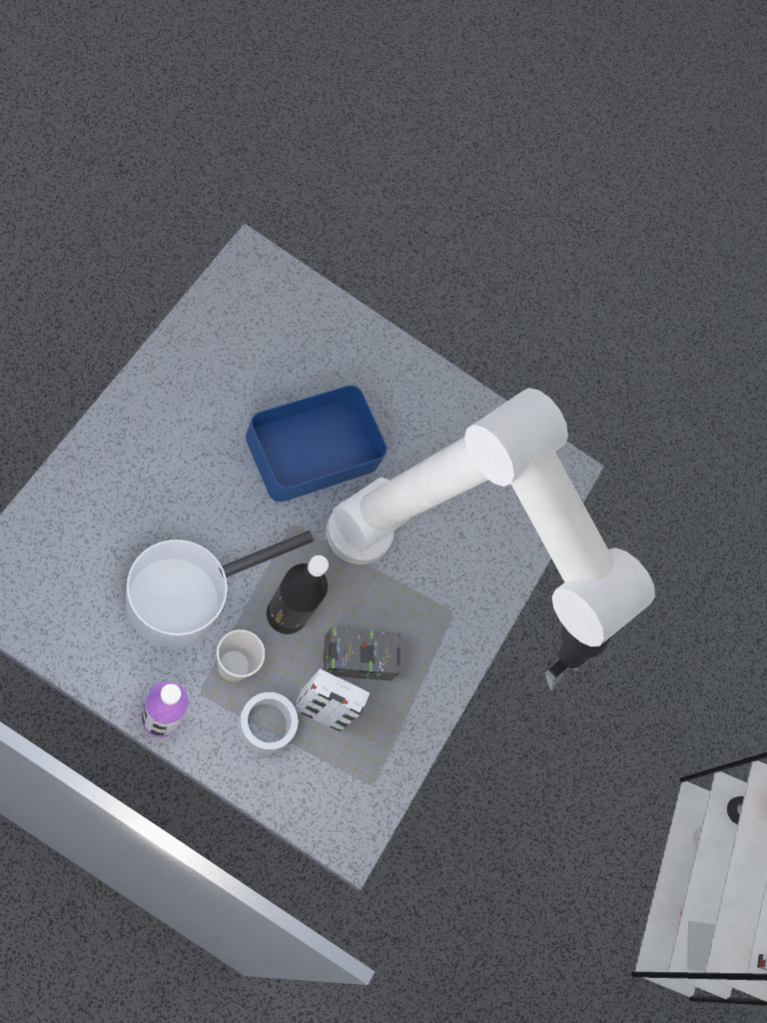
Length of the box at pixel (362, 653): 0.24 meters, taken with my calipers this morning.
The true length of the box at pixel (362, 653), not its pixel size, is 0.24 meters.
